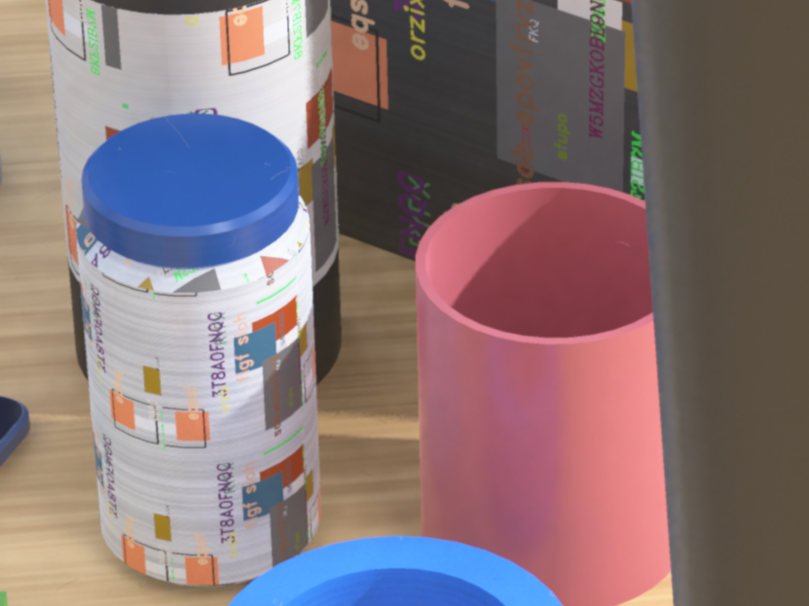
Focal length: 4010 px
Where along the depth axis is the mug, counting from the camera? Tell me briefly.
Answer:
The mug sits about 1174 mm away.
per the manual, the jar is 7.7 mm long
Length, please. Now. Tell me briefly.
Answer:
I think there's been a mix-up: it looks like 145 mm, not 7.7 mm.
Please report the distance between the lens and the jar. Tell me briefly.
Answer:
I'd estimate 1168 mm.
